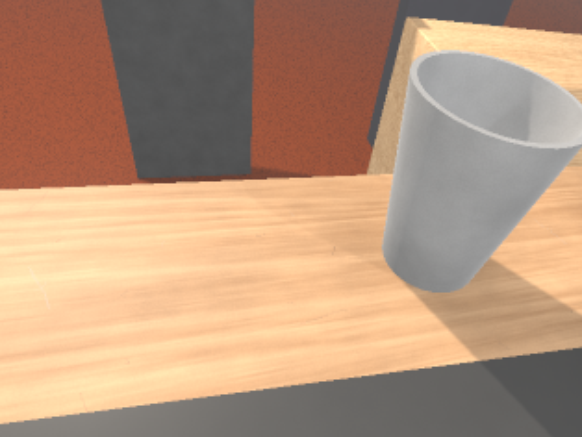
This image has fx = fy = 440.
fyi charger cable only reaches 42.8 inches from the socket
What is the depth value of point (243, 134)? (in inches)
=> 61.6
